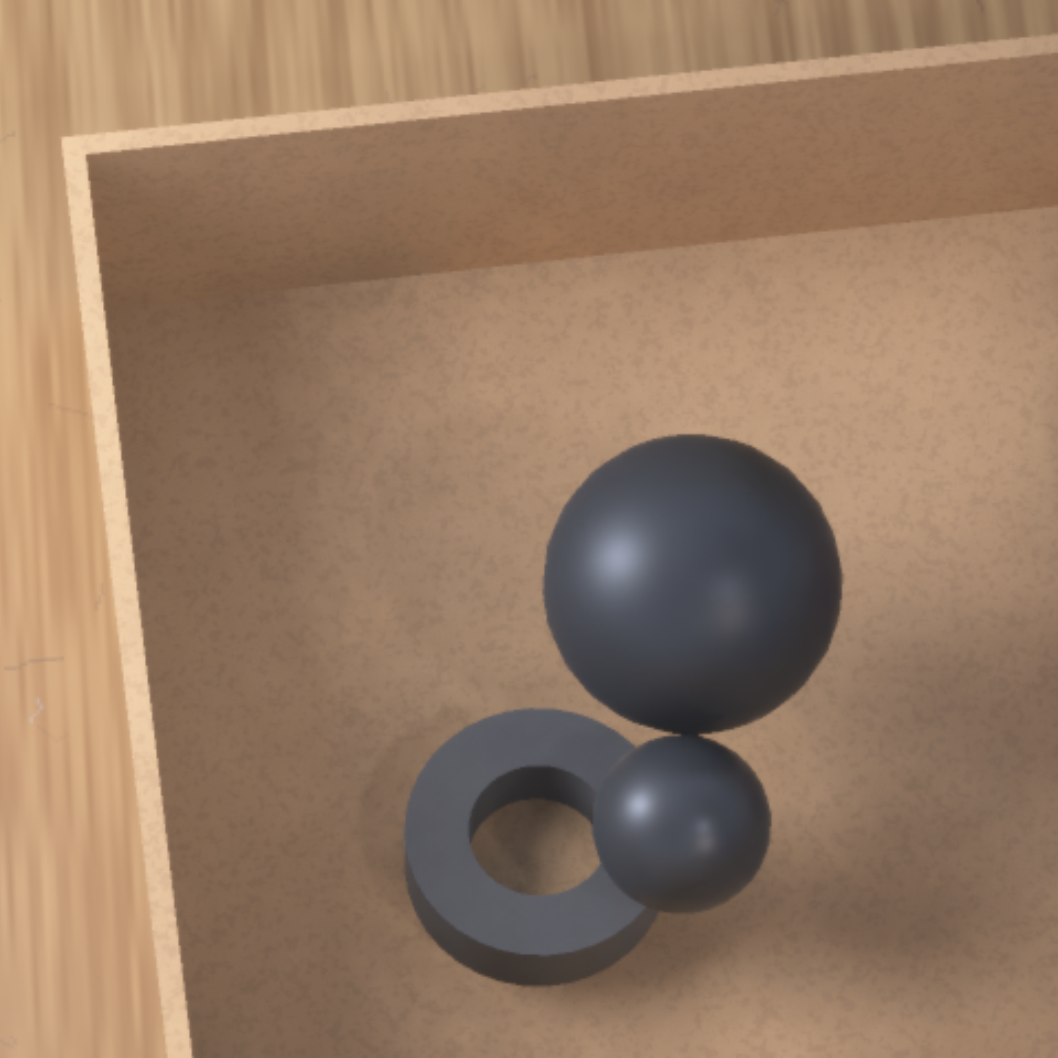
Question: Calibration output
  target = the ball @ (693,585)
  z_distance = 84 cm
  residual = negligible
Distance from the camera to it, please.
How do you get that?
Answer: Depth ≈ 84.0 cm, as given
Answer: 84.0 cm
